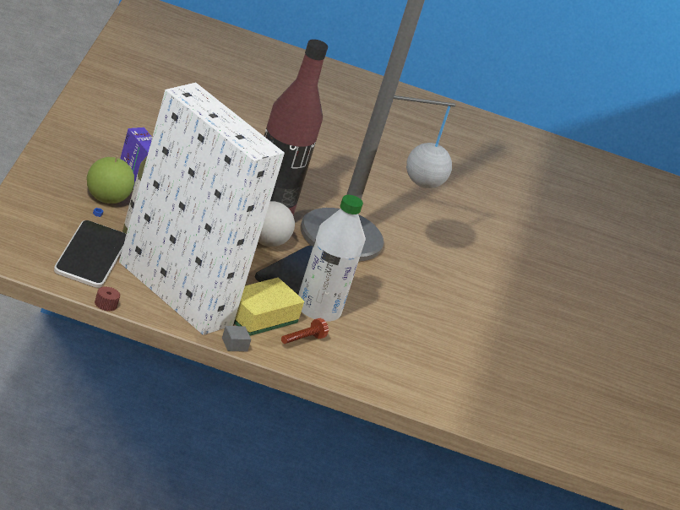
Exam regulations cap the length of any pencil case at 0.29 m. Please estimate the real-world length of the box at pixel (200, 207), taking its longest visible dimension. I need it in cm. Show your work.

Distance from the camera ≈ 384.2 cm
Edges: (170, 305), (228, 108)
Apparent size = √((228 - 170)² + (305 - 108)²) = 205 px
Focal length ≈ 2780 px
Actual size = distance from the camera · apparent size / focal length = 384.2 · 205 / 2780 = 28.3 cm
